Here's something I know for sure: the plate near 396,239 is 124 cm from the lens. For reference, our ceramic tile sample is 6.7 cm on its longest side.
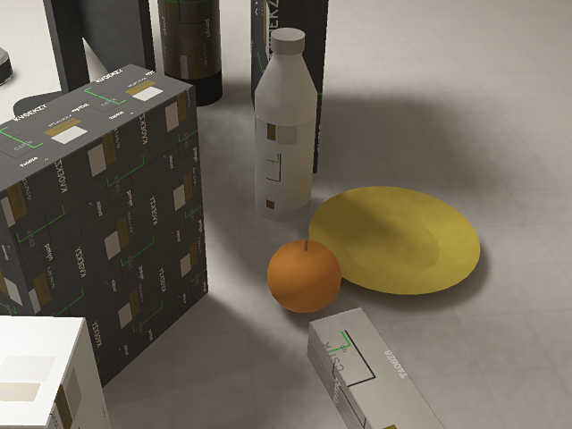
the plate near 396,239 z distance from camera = 124 cm
